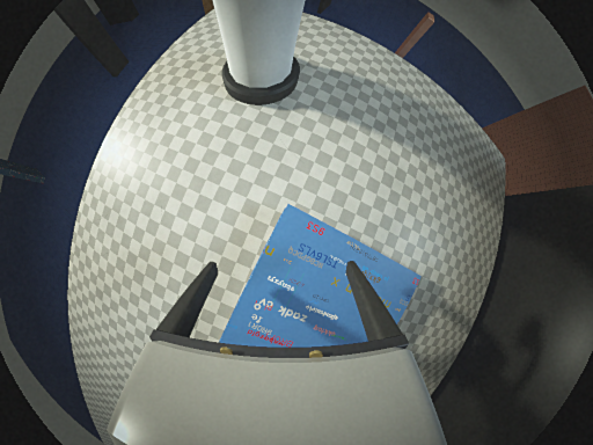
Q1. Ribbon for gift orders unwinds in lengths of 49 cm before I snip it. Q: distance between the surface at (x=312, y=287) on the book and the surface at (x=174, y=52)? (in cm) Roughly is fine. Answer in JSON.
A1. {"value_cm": 36}

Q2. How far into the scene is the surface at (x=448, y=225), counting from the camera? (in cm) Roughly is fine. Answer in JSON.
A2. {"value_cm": 23}

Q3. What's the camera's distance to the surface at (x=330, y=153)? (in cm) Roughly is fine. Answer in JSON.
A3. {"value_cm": 20}

